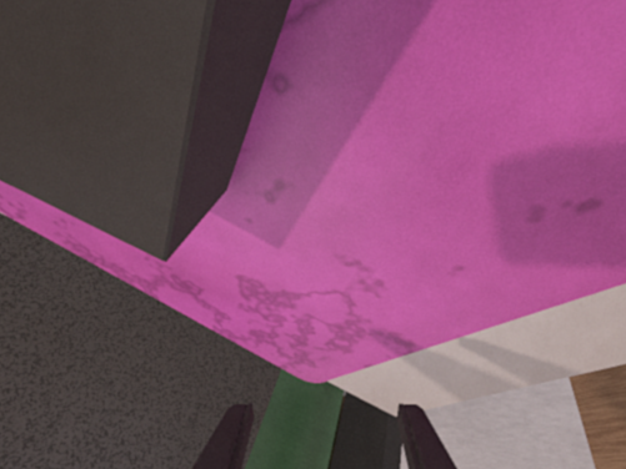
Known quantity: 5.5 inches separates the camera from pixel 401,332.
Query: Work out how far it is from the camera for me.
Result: 5.5 inches.
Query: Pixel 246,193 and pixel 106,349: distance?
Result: 16.4 inches.
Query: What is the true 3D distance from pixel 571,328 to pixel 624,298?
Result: 0.8 inches.
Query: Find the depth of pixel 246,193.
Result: 4.4 inches.
